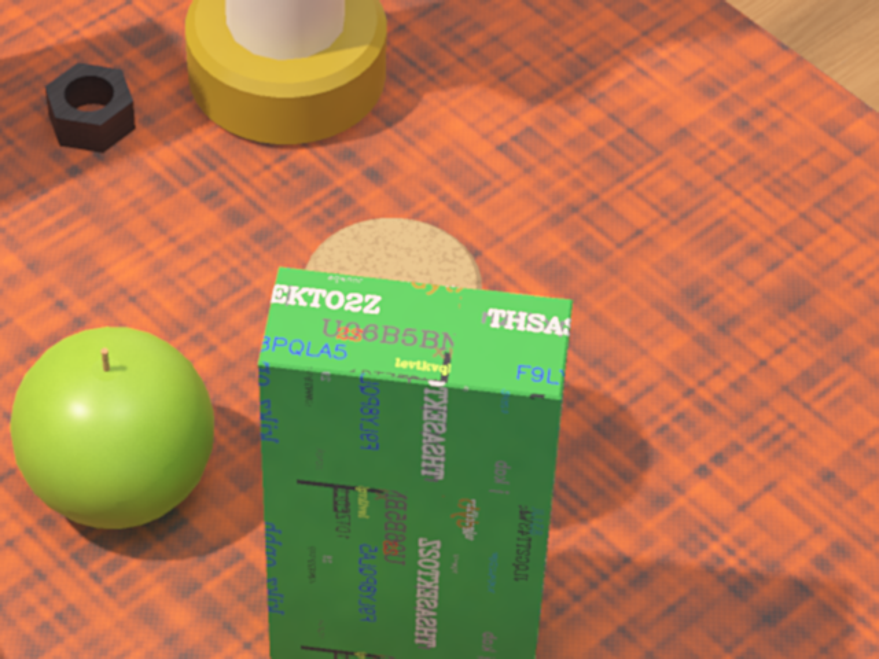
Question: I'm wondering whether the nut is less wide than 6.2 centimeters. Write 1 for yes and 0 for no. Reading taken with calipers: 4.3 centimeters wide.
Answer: 1

